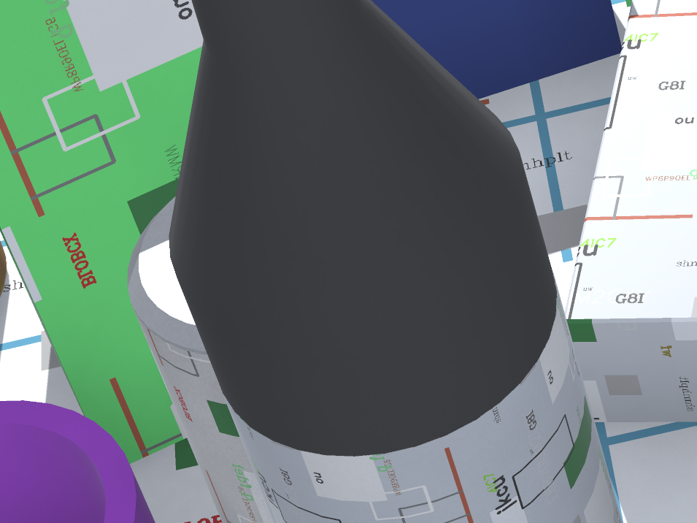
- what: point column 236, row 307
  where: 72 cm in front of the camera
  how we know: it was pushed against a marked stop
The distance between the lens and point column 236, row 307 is 72 cm.
